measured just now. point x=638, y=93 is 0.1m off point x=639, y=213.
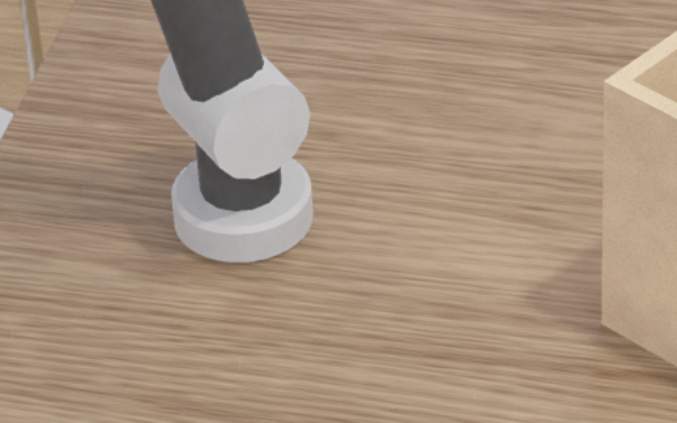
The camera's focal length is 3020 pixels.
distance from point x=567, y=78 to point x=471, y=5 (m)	0.13
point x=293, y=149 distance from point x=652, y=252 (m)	0.3
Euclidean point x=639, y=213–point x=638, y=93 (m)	0.1
